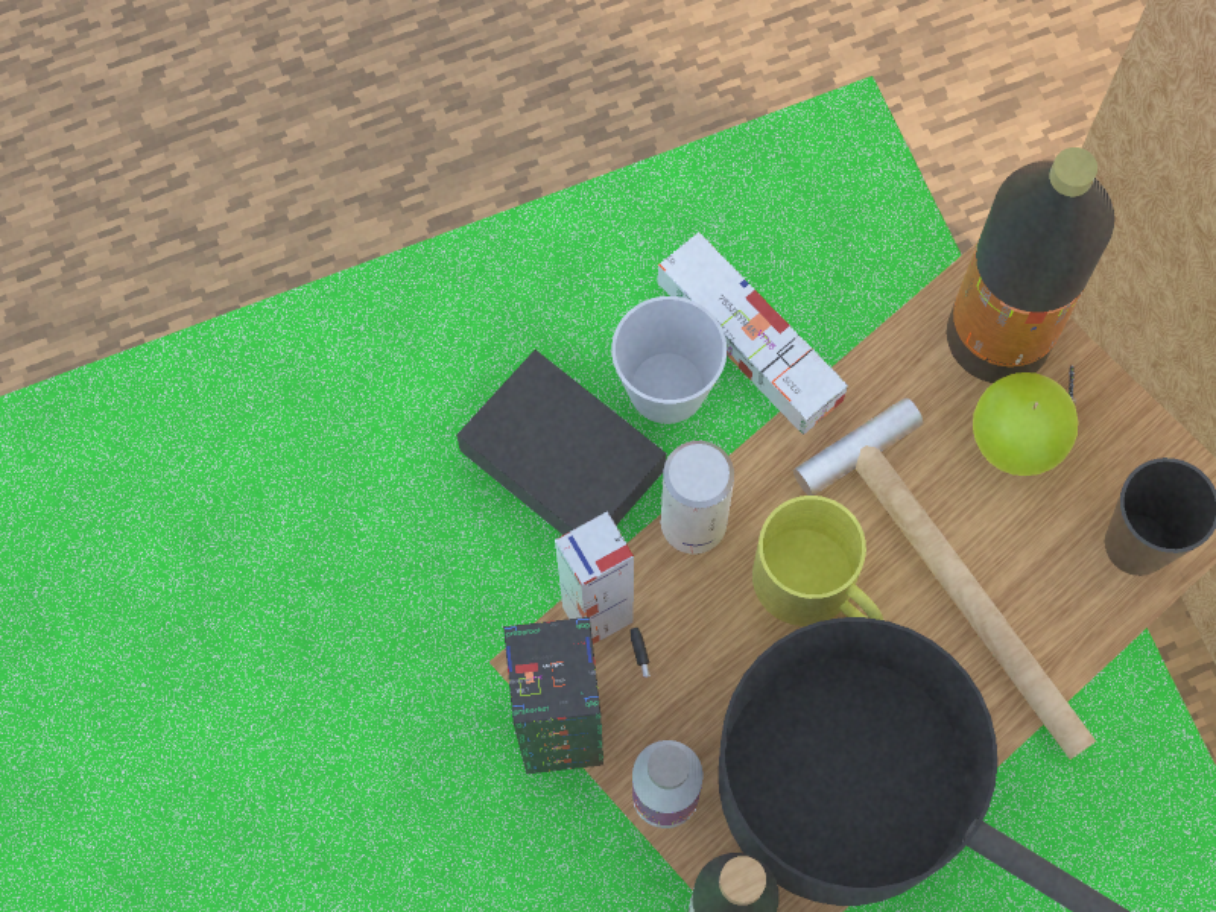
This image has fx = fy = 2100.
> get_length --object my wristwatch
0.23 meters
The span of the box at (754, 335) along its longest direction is 0.2 meters.
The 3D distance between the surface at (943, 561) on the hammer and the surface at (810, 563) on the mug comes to 0.1 meters.
